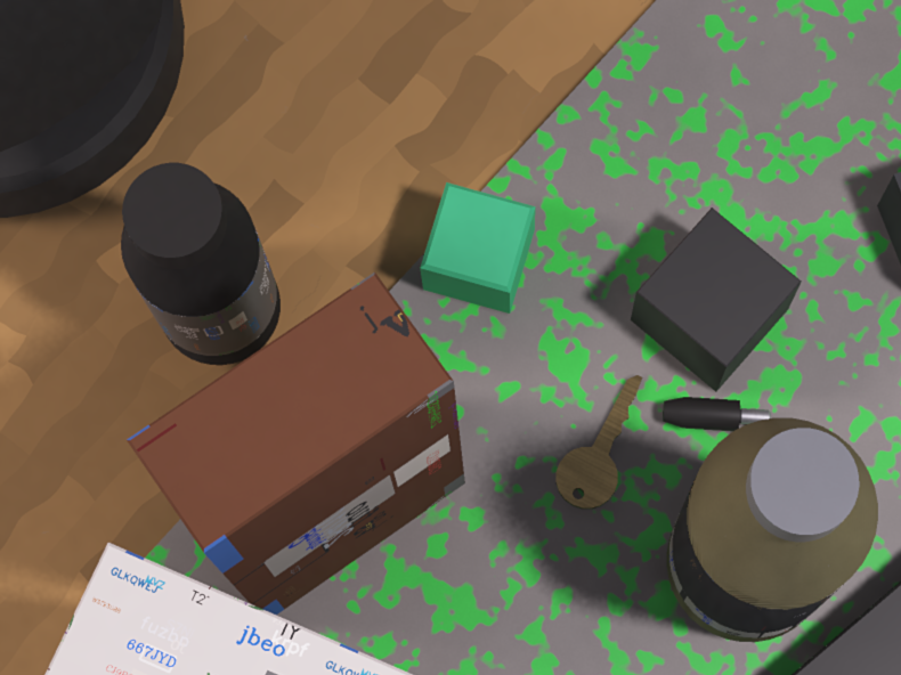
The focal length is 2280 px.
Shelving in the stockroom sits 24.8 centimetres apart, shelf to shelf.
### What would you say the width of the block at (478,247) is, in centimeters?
Approximately 3.3 centimetres.

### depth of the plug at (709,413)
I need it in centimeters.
About 77.9 centimetres from the camera.

